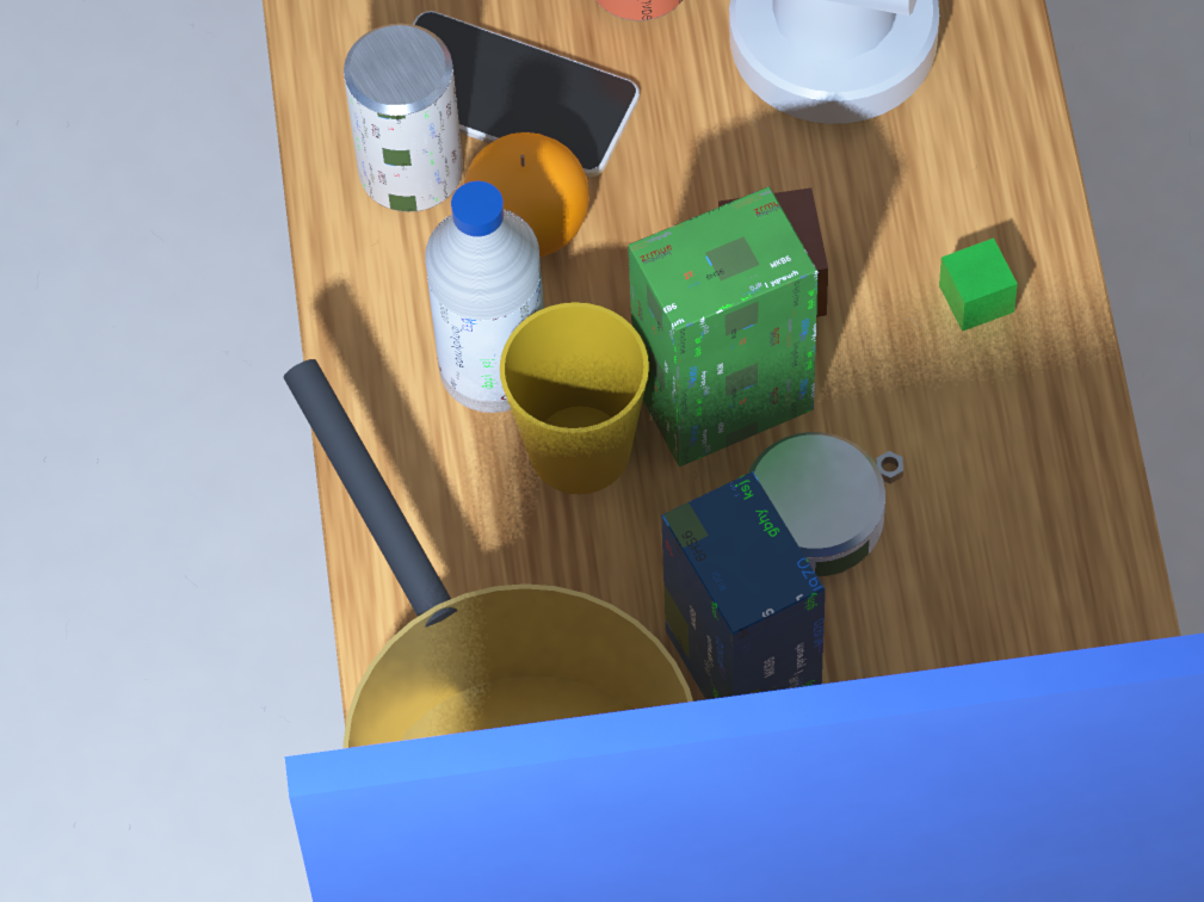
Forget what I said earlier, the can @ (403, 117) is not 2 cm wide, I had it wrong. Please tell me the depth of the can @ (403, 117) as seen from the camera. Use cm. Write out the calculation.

Physical size ≈ 6.5 cm
Edge pixels: (351, 125), (456, 110)
Size in the image = √((456 - 351)² + (125 - 110)²) = 106 px
Focal length ≈ 4420 px
Distance = focal length · physical size / size in the image = 4420 · 6.5 / 106 = 271.0 cm
